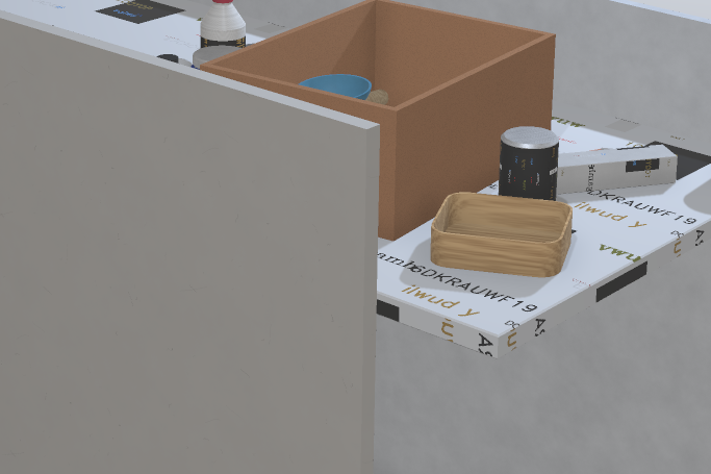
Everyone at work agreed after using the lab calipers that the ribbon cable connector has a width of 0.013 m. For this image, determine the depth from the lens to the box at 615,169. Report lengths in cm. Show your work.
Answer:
True size: about 5.2 cm
Edges: (614, 149), (617, 188)
Size in the image = sqrt((617 - 614)^2 + (188 - 149)^2) = 39 px
Focal length: about 1930 px
Distance = focal length * true size / size in the image = 1930 * 5.2 / 39 = 257.3 cm
